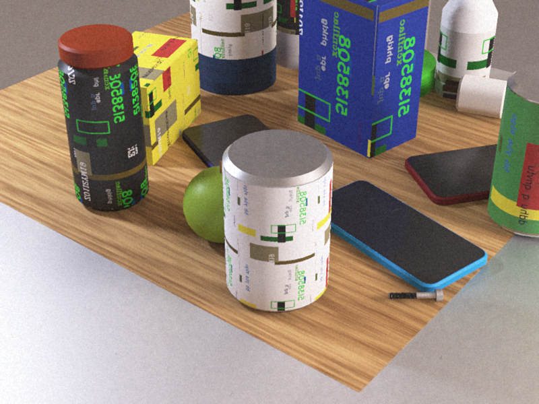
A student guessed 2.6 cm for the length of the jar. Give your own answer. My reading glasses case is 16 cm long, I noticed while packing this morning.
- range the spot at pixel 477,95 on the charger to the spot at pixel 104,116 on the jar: 37.5 cm
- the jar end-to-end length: 14.9 cm
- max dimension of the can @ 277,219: 12.6 cm
